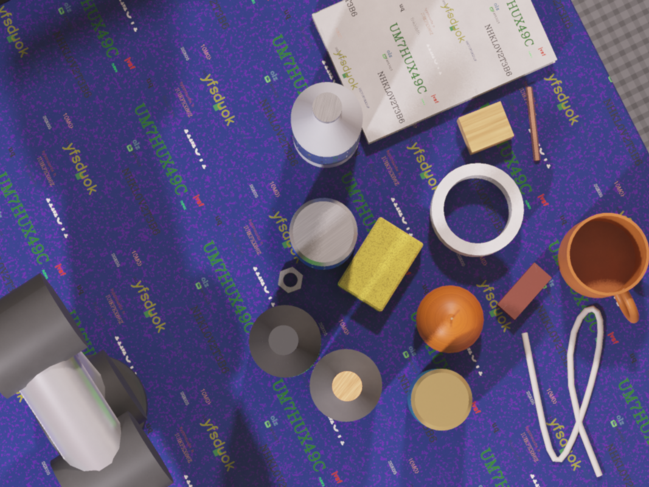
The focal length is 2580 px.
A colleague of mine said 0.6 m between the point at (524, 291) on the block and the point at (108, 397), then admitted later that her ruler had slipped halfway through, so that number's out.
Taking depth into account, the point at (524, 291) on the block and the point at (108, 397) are 0.5 m apart.
